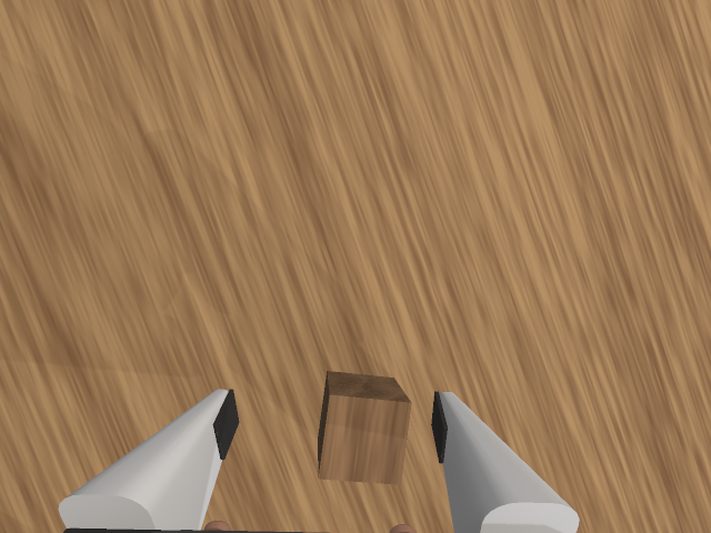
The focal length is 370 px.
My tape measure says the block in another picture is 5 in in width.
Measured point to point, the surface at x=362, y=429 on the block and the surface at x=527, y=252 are 4 in apart.
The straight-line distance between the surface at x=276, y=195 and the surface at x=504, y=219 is 3 in.
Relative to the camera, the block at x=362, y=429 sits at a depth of 5 in.
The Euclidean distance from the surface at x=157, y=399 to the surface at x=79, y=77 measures 5 in.
